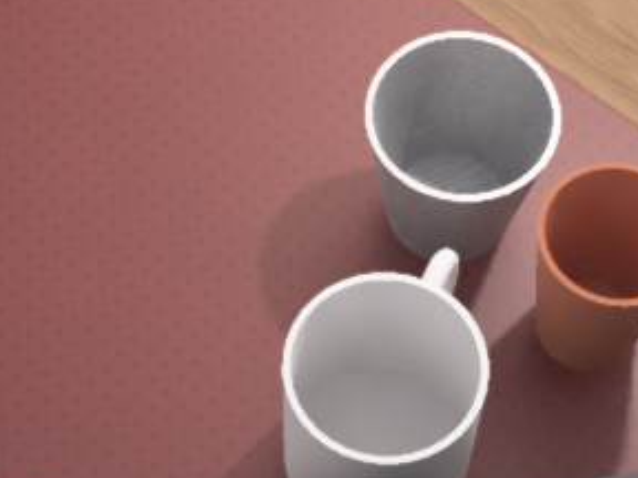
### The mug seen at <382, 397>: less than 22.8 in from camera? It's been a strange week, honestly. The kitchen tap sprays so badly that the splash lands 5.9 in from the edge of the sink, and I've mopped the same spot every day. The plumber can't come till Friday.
no

